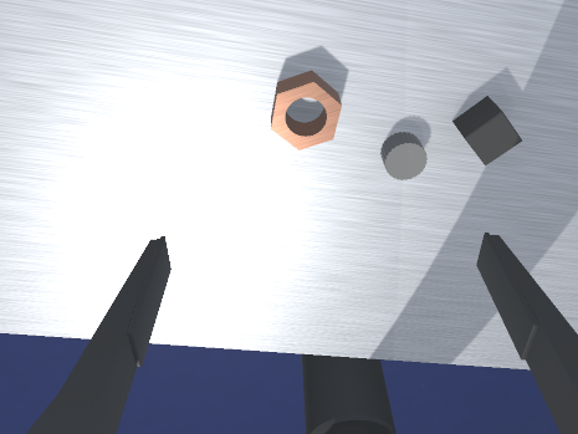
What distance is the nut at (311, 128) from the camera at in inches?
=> Looks like 12 inches.
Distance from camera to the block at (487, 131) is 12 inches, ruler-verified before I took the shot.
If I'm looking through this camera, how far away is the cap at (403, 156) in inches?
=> The depth is 12.8 inches.
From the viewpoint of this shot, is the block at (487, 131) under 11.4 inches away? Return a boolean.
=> False
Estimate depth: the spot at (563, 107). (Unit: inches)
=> 12.8 inches.
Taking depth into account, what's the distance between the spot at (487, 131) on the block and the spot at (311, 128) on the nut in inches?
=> 4.4 inches
